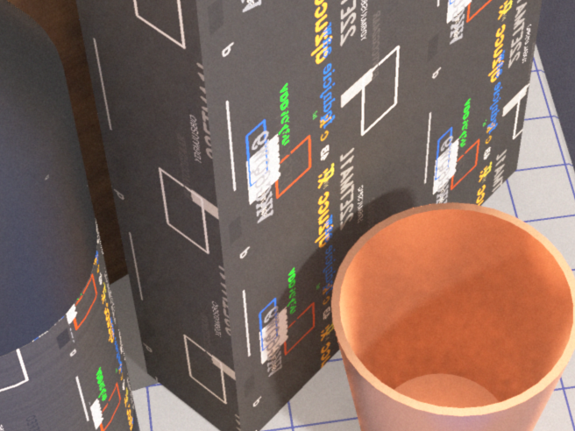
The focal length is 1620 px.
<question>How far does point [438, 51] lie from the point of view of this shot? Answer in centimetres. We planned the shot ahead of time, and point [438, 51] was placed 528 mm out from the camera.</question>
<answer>52.8 centimeters</answer>
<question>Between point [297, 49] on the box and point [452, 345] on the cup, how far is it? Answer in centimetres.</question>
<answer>Approximately 17.6 centimeters</answer>
